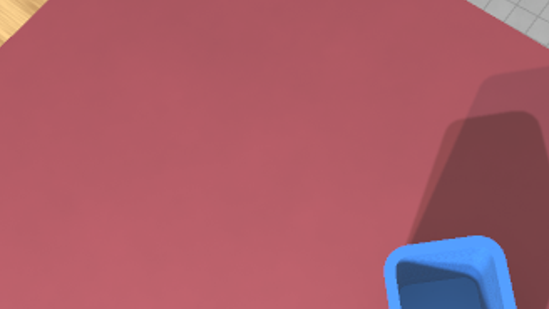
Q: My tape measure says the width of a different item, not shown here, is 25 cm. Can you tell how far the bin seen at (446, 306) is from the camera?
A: 38 cm
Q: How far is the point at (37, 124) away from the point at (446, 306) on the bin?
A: 31 cm
